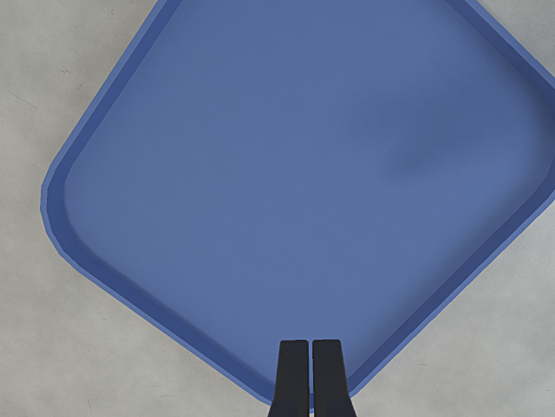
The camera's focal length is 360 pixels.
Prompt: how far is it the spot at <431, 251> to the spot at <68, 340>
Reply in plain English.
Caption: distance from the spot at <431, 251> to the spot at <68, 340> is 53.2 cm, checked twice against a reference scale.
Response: I get 53.2 cm.

